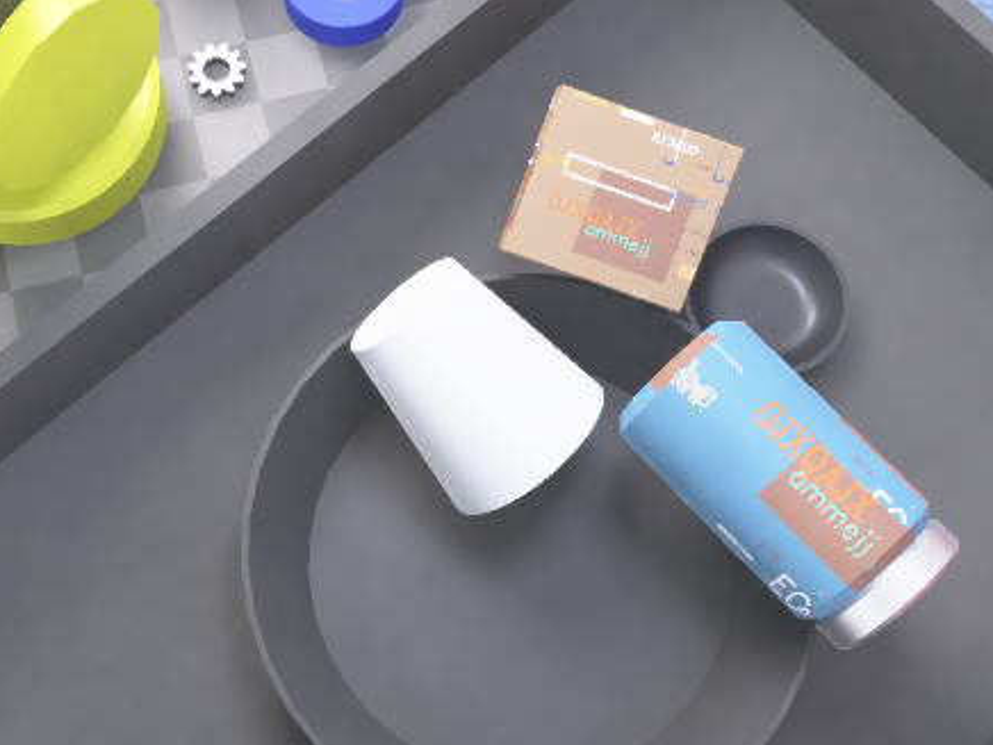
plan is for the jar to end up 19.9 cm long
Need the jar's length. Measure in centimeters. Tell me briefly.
Around 12.3 cm long.
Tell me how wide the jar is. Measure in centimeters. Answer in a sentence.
That'd be about 6.4 cm.
